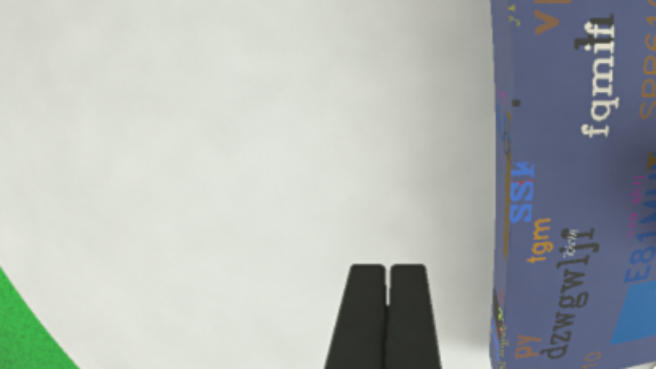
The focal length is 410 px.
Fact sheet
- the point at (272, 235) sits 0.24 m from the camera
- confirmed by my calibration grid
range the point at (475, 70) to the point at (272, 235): 0.15 m
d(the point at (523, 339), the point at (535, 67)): 0.15 m
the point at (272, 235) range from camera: 0.24 m
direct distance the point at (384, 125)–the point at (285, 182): 0.06 m
